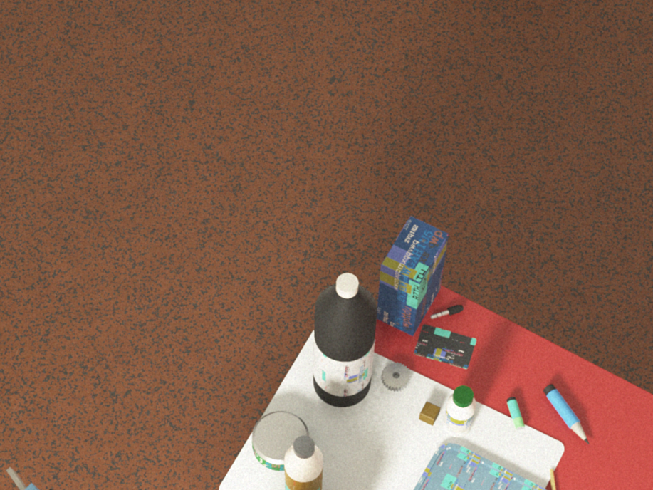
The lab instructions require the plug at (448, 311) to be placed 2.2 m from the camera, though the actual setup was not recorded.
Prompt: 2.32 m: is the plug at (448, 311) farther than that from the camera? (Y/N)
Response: Y

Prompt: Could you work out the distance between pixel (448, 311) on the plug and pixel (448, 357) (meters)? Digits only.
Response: 0.07

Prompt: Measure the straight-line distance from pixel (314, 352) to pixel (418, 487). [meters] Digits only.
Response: 0.25

